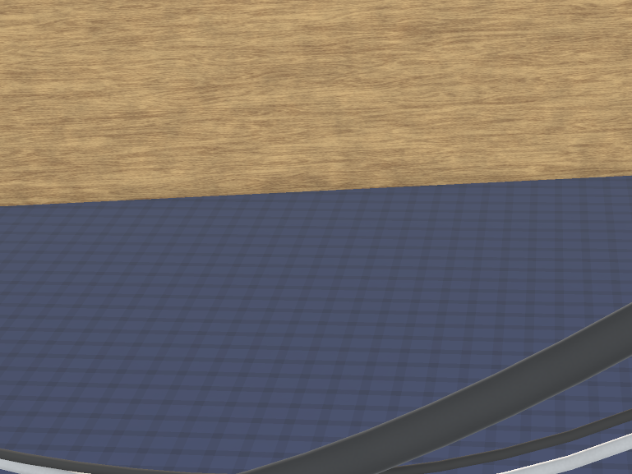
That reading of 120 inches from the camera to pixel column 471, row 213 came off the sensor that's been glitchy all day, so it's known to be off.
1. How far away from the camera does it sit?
Approximately 132.1 inches.
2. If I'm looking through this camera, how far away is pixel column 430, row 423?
Approximately 16.1 inches.
